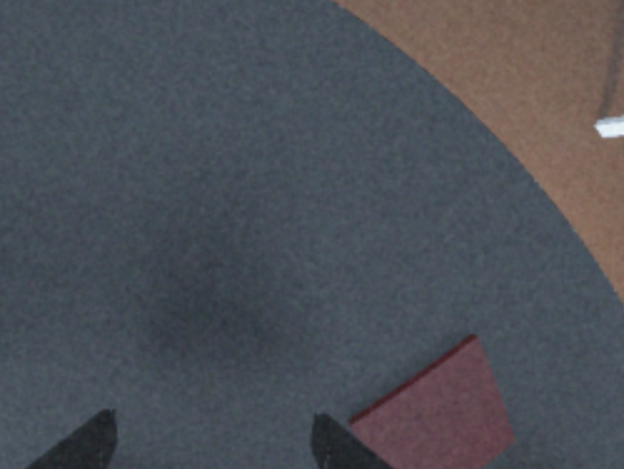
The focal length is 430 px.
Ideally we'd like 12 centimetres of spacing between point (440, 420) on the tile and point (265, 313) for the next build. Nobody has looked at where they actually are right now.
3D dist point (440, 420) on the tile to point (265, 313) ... 9 centimetres
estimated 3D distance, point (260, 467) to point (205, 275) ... 8 centimetres
